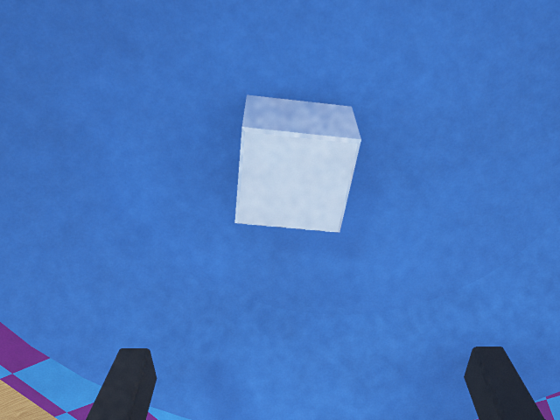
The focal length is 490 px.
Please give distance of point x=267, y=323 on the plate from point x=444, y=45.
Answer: ~4.1 in
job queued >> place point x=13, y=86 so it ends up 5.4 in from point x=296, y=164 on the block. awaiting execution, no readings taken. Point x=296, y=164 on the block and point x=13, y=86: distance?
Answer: ~2.7 in
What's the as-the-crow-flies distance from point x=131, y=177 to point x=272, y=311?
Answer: ~2.6 in
